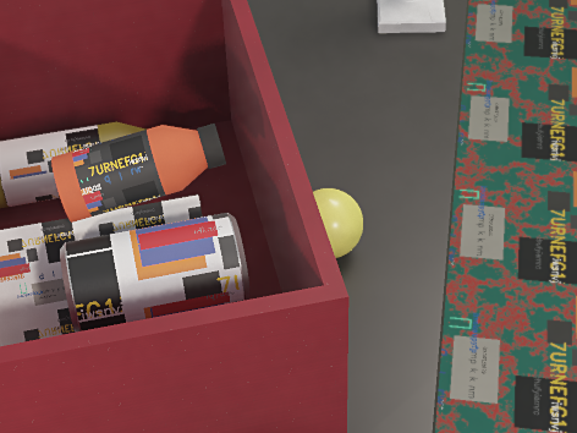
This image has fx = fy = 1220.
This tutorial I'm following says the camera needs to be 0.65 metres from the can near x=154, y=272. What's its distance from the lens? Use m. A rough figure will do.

0.81

